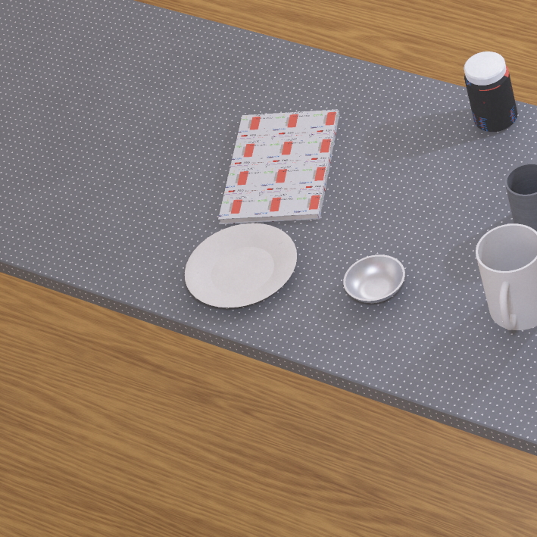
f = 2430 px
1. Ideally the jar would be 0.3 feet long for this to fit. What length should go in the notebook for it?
0.4 feet
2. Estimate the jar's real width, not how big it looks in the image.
0.2 feet
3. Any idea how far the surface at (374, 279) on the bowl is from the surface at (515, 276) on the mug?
0.9 feet
